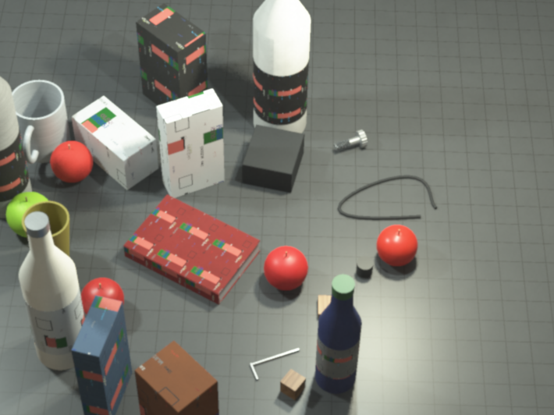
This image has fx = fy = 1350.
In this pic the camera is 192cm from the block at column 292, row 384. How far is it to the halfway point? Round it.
96cm.

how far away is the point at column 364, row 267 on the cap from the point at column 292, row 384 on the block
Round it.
24cm.

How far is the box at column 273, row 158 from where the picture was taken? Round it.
215cm.

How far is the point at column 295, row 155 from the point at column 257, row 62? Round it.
16cm.

